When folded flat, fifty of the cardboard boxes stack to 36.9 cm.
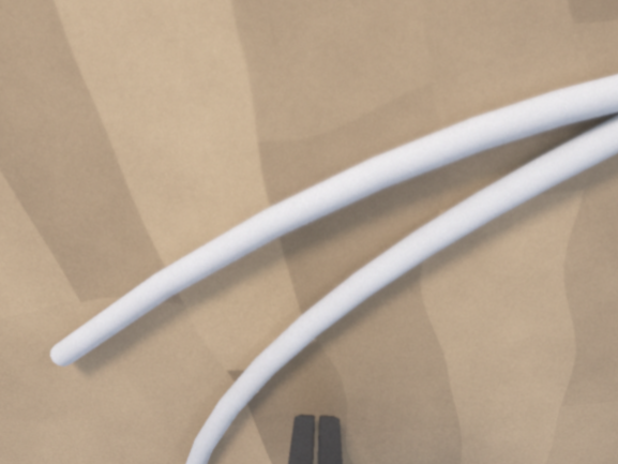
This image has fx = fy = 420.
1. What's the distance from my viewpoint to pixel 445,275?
Relative to the camera, pixel 445,275 sits at a depth of 9.6 cm.
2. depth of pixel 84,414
The z-distance from the camera to pixel 84,414 is 12.5 cm.
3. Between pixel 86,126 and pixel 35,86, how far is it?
Measured point to point, pixel 35,86 and pixel 86,126 are 1 cm apart.
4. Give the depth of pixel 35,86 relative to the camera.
The camera is separated from pixel 35,86 by 7.9 cm.
